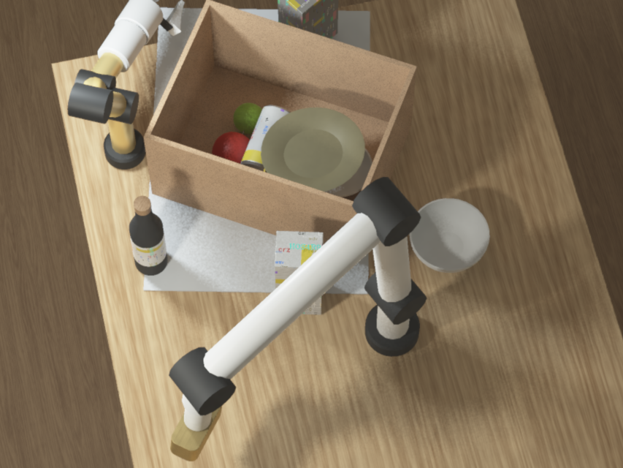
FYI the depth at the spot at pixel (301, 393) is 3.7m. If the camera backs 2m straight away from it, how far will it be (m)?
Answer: It works out to 5.7m.
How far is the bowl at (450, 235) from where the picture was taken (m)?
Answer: The depth is 3.83m.
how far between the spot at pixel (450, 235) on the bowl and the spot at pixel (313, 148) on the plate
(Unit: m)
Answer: It comes to 0.3m.
